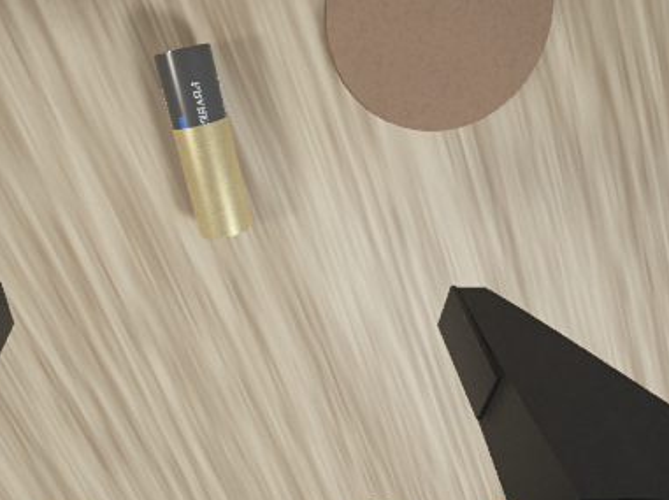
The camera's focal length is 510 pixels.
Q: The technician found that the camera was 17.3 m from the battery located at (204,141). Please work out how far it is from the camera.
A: That 17.3 m doesn't fit this picture. I'd estimate 17.3 cm.
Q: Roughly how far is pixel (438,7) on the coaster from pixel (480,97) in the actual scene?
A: 4 cm
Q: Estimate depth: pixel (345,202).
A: 21.8 cm
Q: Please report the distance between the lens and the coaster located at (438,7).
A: 19.6 cm
